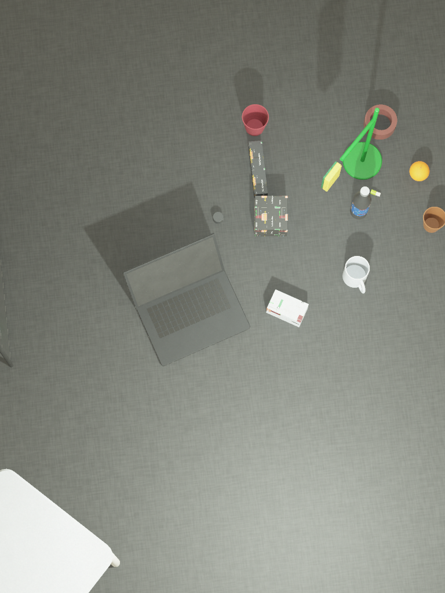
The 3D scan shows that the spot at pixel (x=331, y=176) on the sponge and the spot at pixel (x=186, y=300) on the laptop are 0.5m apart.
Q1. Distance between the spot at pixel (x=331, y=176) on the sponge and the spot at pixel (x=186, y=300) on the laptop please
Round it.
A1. 0.5m

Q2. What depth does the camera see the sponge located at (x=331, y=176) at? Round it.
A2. 3.6m

